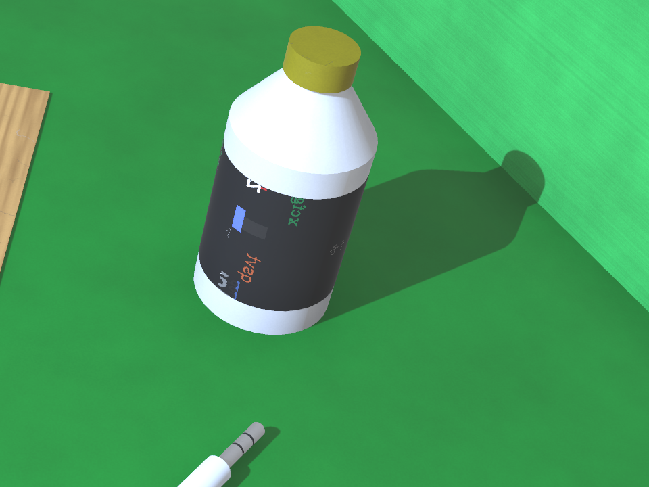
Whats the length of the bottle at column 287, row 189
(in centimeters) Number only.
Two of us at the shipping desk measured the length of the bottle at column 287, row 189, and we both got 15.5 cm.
15.5

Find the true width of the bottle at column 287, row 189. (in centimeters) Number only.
6.9

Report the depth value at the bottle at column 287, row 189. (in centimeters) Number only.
59.9

